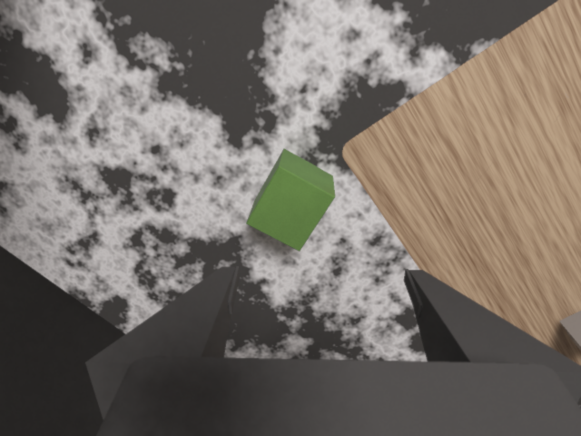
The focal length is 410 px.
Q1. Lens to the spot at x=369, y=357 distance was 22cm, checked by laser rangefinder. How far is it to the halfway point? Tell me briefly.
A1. Going by the figure you gave, it's 11cm.

